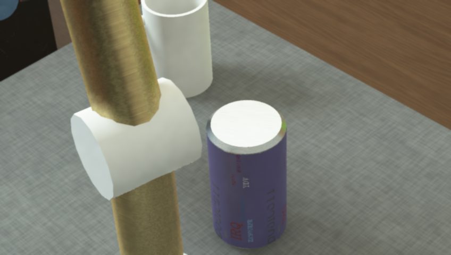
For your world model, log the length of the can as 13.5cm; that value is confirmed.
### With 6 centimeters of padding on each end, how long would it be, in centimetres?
25.5

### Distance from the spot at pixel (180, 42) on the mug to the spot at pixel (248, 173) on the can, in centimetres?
23.1

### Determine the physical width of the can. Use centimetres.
6.6

